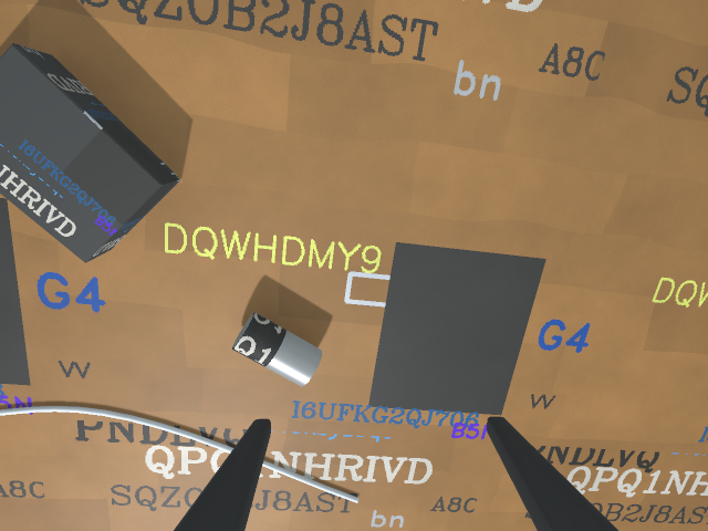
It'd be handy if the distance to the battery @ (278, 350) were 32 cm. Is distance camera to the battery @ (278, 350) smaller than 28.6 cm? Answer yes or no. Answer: yes
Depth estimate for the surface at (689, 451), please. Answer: 32.1 cm
